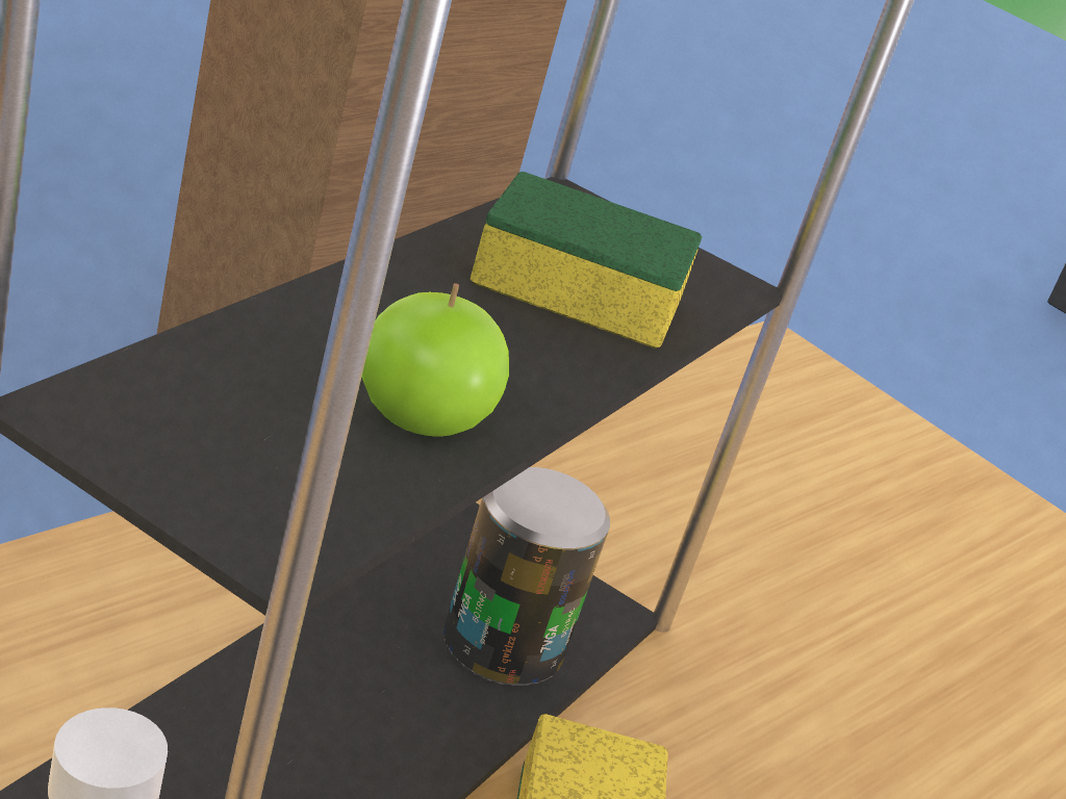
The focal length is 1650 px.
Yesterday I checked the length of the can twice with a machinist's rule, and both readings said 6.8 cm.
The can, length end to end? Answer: 6.8 cm
